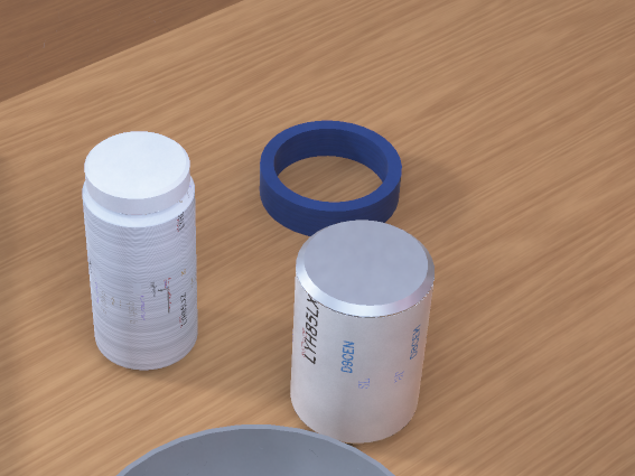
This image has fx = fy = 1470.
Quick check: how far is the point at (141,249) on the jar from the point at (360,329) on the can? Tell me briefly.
Around 13 cm, point to point.
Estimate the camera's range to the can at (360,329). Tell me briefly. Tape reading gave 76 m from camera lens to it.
It looks closer to 76 cm, so I'd double-check that 76 m.
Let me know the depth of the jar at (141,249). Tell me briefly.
Roughly 79 cm.
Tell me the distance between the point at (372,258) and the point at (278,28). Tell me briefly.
39 cm or so.
